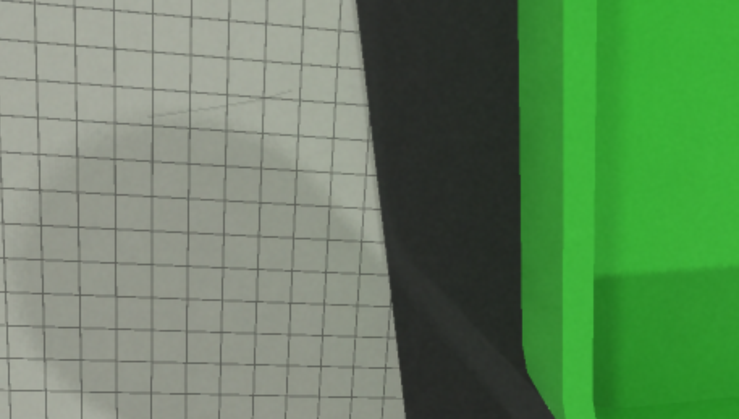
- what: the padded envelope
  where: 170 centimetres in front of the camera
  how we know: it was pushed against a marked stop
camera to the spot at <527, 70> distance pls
23.9 centimetres
